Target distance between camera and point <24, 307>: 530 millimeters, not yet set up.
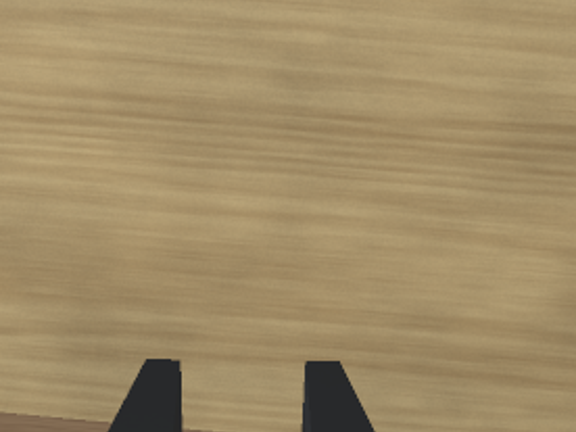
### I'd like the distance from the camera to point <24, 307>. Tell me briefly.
In camera coordinates, point <24, 307> has a depth of 305 millimeters.

